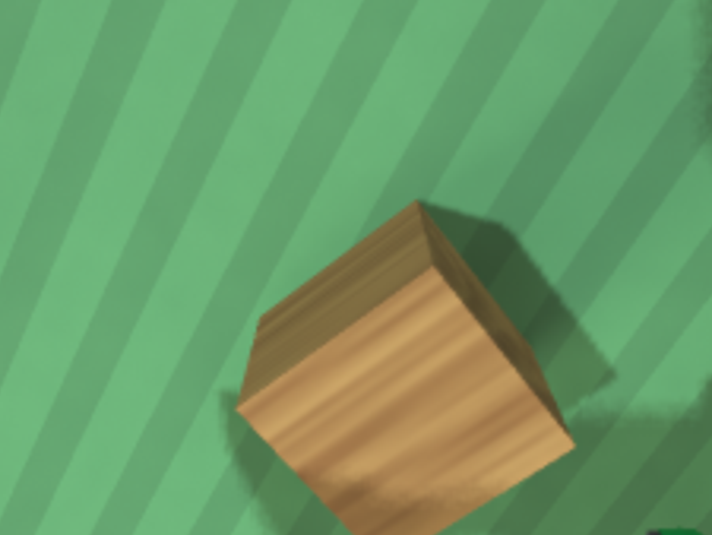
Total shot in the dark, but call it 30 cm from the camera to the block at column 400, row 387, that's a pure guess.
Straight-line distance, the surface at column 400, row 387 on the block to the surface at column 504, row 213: 5 cm.
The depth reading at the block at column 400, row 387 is 14 cm.
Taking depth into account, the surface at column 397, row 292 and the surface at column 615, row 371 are 7 cm apart.
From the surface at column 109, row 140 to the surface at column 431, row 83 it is 6 cm.
